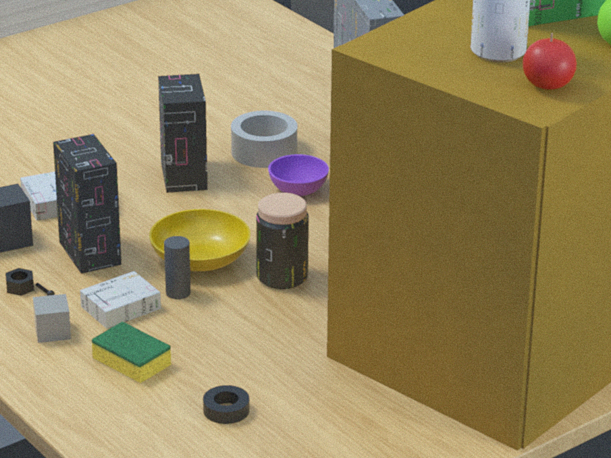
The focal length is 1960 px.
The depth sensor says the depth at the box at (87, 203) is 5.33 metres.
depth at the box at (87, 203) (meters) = 5.33
